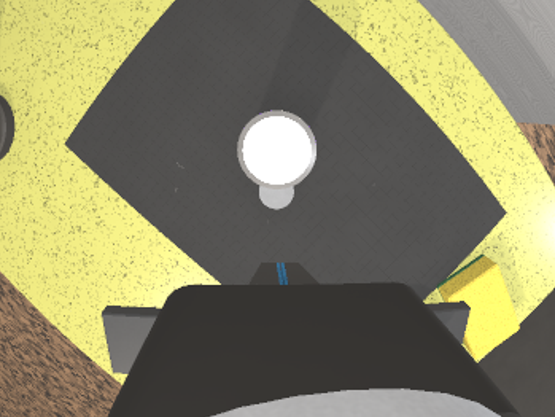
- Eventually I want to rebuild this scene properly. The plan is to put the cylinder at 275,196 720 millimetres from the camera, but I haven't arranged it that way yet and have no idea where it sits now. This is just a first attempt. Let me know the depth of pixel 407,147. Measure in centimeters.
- Around 38.2cm
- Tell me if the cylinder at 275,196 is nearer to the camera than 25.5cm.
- No
